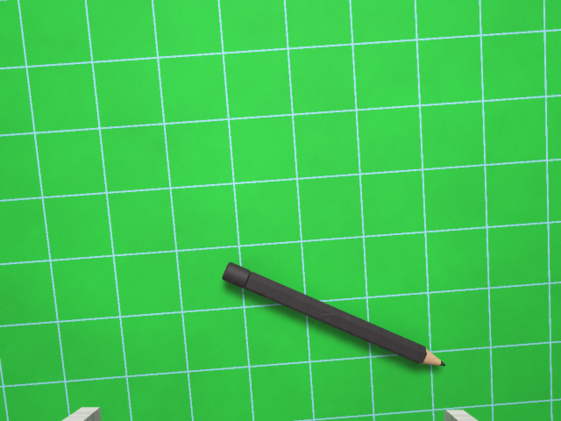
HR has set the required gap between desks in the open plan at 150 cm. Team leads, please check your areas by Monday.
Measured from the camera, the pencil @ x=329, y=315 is 20 cm away.
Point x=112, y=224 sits 20.4 cm from the camera.
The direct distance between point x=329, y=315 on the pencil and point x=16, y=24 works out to 23.4 cm.
